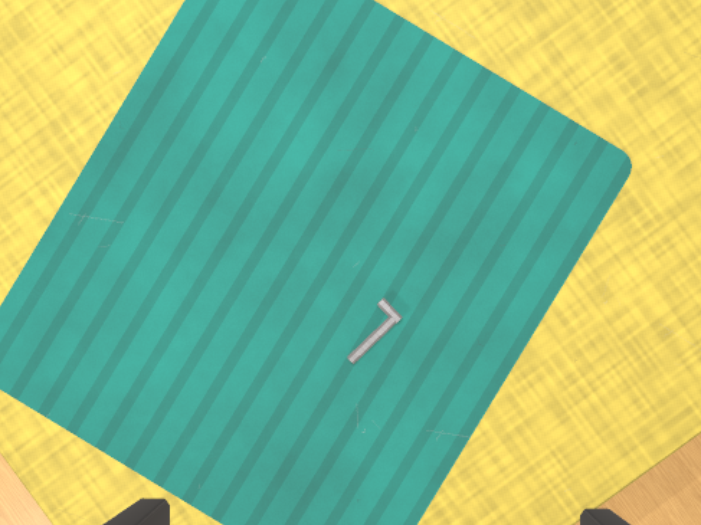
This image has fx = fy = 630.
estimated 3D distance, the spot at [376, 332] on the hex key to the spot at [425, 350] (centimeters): 2.8
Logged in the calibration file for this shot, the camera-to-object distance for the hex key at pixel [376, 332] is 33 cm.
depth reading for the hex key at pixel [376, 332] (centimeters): 33
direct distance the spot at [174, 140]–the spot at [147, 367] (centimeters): 12.3
